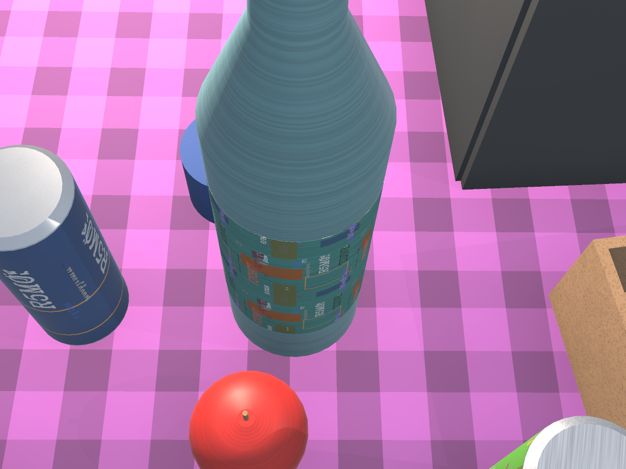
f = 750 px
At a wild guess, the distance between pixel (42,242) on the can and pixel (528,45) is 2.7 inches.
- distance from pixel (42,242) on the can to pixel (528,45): 9.6 inches
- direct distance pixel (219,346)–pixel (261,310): 2.7 inches
